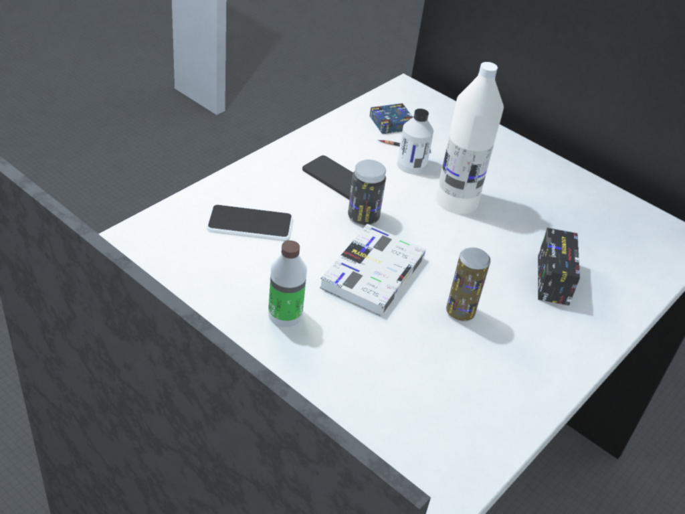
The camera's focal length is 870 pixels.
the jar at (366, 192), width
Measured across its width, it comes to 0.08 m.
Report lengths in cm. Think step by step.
Actual size ≈ 8.0 cm (as stated)
No estimate is needed, so the answer is 8.0 cm.
